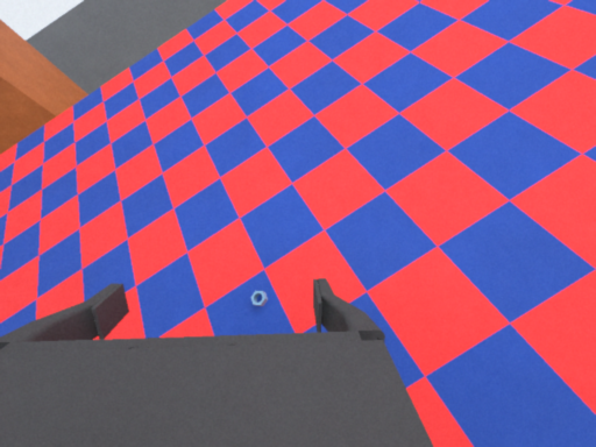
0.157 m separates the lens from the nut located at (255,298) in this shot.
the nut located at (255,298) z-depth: 0.157 m
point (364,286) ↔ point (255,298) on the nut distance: 0.063 m
